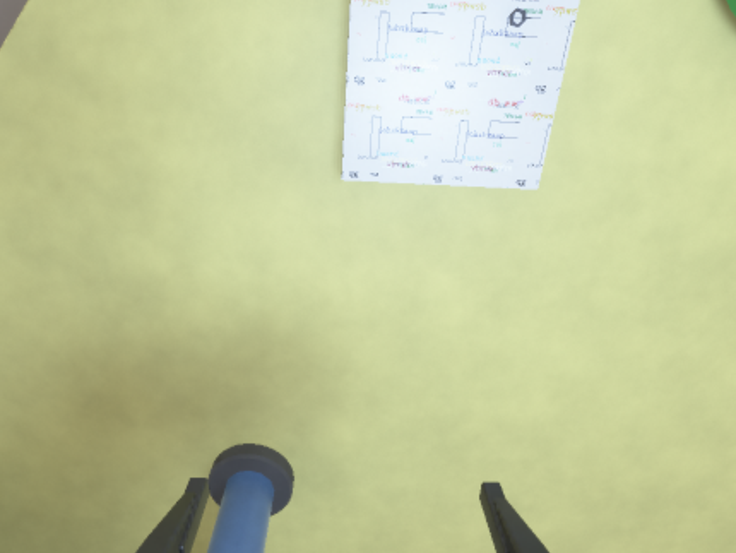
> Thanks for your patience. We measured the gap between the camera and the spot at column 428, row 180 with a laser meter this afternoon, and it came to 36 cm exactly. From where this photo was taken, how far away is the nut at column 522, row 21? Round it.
~33 cm.
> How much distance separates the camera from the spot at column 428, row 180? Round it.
36 cm.
